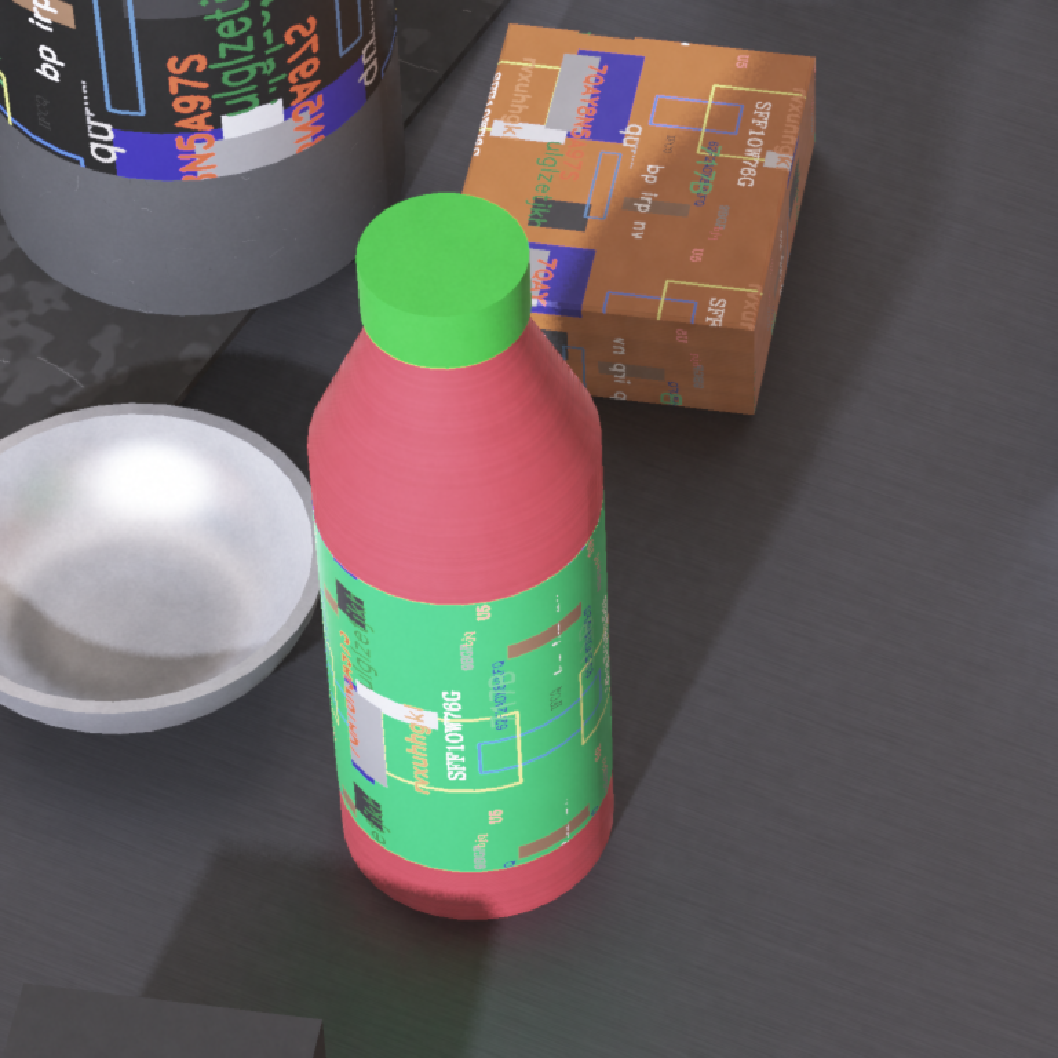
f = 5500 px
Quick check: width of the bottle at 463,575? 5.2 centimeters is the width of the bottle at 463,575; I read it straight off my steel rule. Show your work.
Real size = 5.2 cm (your figure)
So the width is 5.2 cm.
